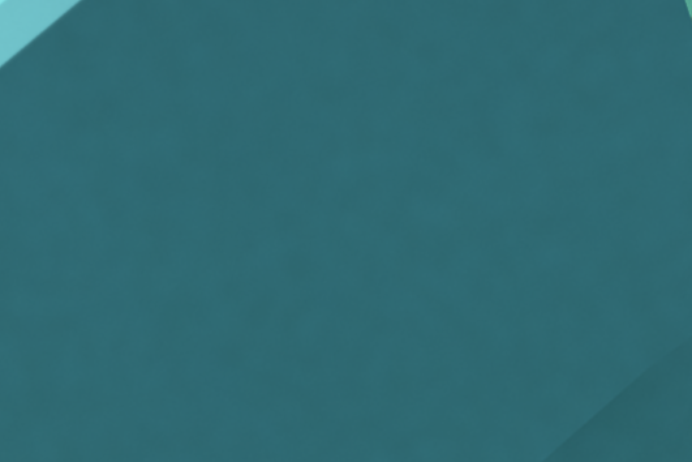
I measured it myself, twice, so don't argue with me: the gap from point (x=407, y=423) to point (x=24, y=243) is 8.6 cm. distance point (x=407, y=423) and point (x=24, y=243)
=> Straight line: 8.6 cm.
